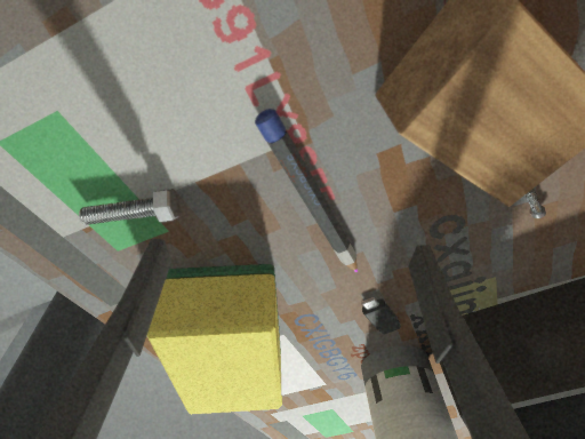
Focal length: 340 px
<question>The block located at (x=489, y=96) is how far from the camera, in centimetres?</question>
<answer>10 centimeters</answer>
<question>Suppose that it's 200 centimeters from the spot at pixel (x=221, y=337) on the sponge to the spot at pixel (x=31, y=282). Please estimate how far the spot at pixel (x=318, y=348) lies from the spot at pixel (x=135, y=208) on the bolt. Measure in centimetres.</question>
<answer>17 centimeters</answer>
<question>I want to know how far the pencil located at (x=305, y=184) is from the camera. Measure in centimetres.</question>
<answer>15 centimeters</answer>
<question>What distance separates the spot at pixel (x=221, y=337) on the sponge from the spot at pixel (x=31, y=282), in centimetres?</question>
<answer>200 centimeters</answer>
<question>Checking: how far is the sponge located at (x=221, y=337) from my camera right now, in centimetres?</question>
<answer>17 centimeters</answer>
